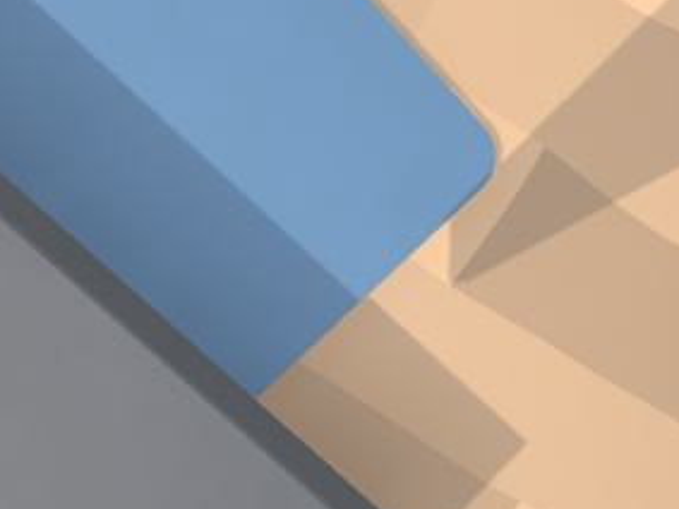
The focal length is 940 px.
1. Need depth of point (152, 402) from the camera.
The camera is 195 mm from point (152, 402).
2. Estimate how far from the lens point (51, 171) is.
Somewhere near 223 mm.
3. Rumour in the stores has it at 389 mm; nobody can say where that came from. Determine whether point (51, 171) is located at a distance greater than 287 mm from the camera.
Nope.
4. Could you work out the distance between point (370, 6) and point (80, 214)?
The distance is about 84 mm.
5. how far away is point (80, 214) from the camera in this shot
224 mm from the camera.
